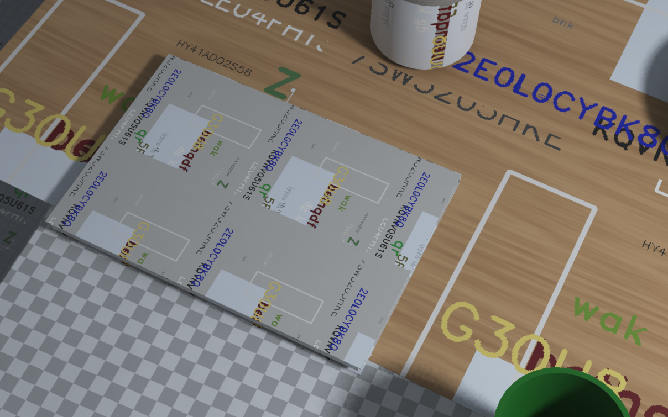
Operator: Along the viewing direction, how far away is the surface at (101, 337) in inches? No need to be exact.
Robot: About 24 in.
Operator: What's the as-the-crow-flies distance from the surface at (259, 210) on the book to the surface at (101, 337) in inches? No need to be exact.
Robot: approx 5 in
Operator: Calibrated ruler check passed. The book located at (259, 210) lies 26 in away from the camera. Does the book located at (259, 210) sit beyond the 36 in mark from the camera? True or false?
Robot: false
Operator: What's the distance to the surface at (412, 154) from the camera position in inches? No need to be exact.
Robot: 27 in from the camera.
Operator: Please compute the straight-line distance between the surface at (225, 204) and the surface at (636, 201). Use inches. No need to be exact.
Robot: Straight line: 10 in.
